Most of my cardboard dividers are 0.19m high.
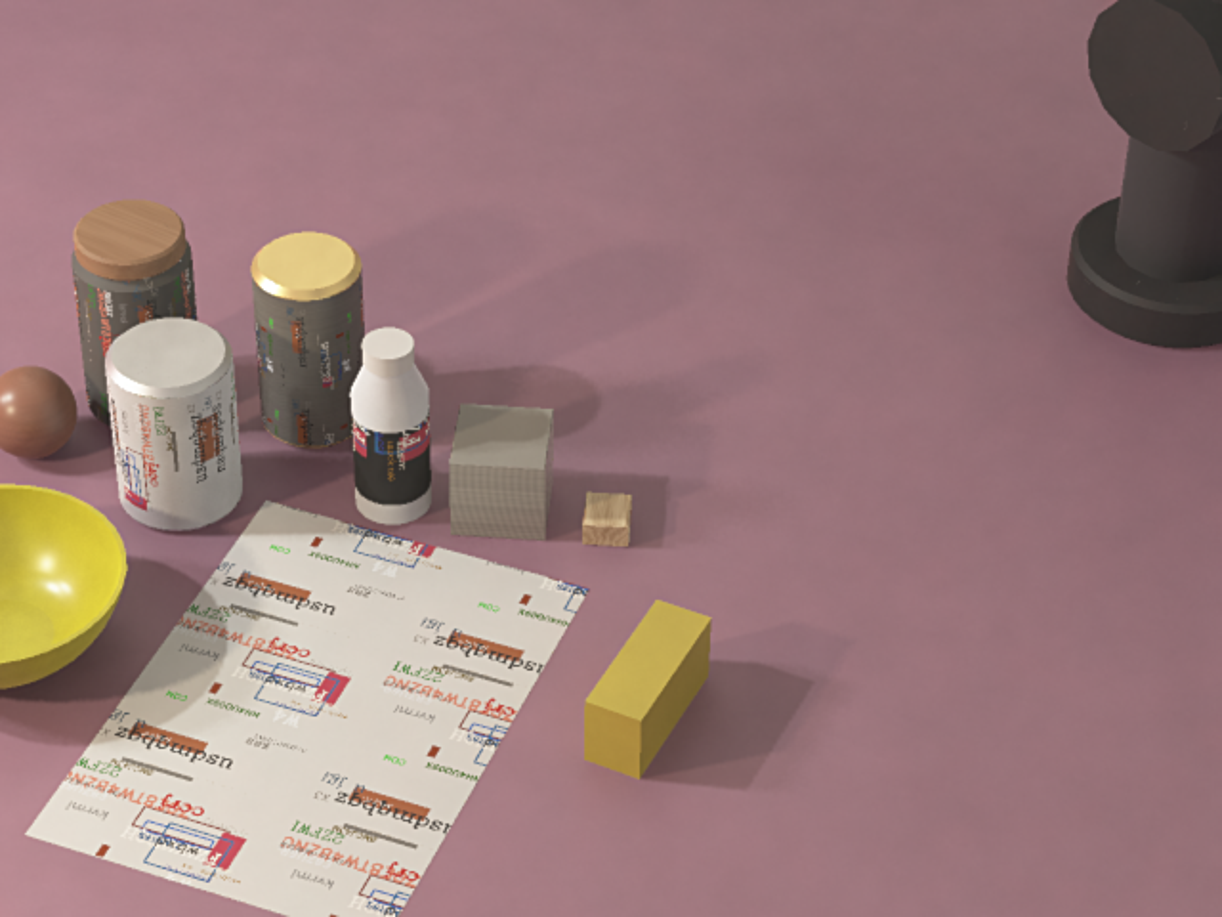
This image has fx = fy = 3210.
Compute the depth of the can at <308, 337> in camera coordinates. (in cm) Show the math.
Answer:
Real size ≈ 13.3 cm
Edges: (305, 233), (314, 447)
Apparent size = √((314 - 305)² + (447 - 233)²) = 214 px
Depth = focal length × real size / apparent size = 3210 × 13.3 / 214 = 199.5 cm
